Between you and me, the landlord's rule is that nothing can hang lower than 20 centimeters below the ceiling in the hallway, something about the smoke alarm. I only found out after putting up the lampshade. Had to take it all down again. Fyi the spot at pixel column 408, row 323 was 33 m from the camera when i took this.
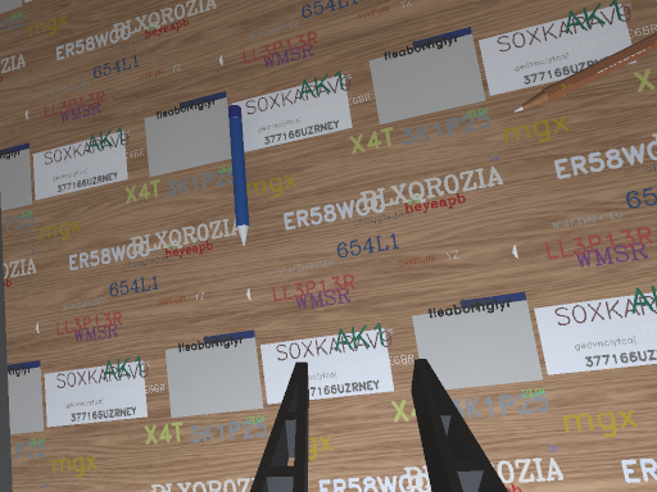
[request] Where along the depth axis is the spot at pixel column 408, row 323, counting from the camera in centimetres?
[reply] 33 m can't be right. It looks like about 33 centimeters.
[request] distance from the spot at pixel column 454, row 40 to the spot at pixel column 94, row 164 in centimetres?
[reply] 32.2 centimeters
